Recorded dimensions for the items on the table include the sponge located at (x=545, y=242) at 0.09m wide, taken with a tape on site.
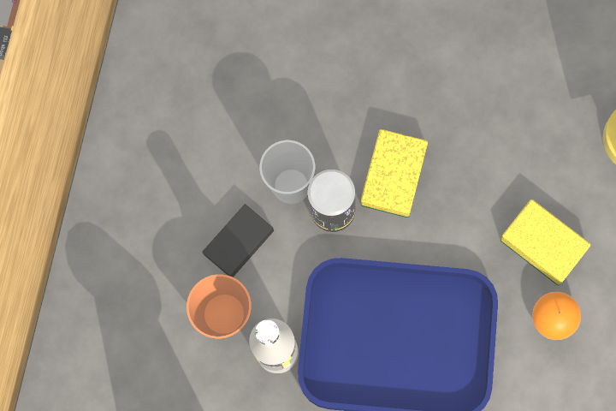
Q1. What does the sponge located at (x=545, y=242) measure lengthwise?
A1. The longest visible dimension of the sponge located at (x=545, y=242) is 0.13m.

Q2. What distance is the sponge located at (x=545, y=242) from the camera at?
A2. The depth of the sponge located at (x=545, y=242) is 2.38m.

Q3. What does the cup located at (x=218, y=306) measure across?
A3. The true width of the cup located at (x=218, y=306) is 0.11m.

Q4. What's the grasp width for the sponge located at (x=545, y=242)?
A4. The width of the sponge located at (x=545, y=242) is 0.09m.

